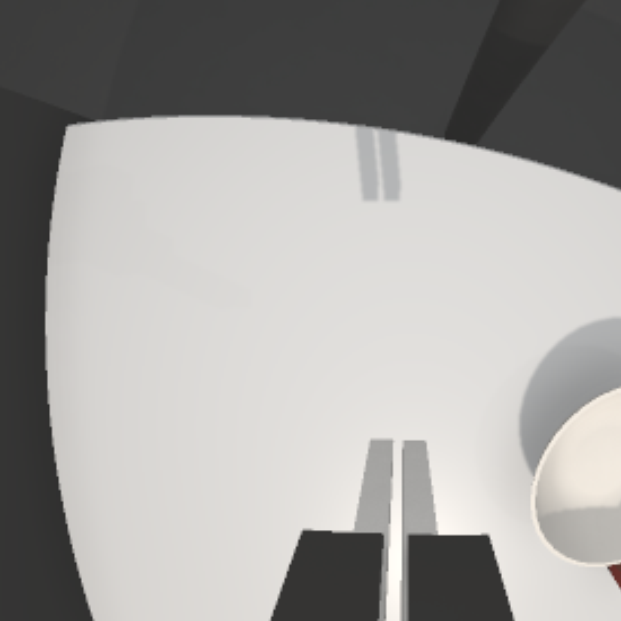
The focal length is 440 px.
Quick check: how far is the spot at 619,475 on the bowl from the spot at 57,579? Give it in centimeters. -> 48.3
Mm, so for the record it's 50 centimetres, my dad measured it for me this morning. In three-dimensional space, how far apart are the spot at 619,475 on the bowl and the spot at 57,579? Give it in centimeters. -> 50
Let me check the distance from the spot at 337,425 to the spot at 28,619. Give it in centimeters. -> 33
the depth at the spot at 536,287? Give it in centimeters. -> 25.6
